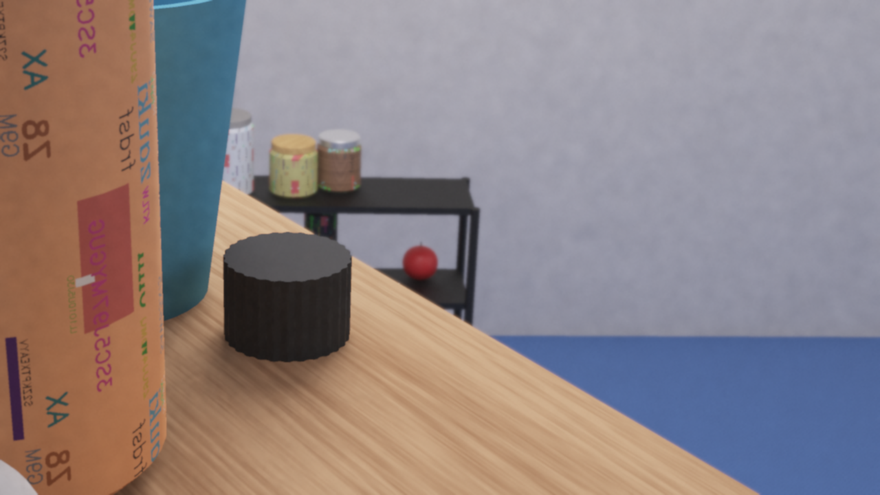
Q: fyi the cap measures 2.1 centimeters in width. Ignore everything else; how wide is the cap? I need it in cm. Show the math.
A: Actual span ≈ 2.1 cm, as given
So the width is 2.1 cm.
